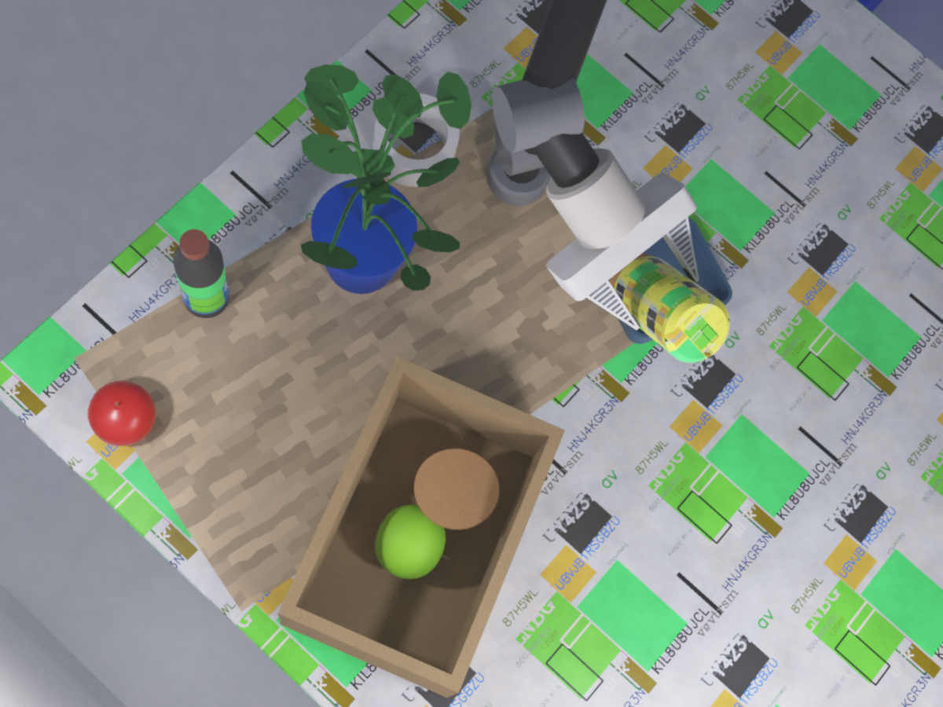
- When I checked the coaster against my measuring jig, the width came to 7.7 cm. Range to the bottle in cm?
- 115.4 cm
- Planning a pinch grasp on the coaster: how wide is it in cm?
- 7.7 cm
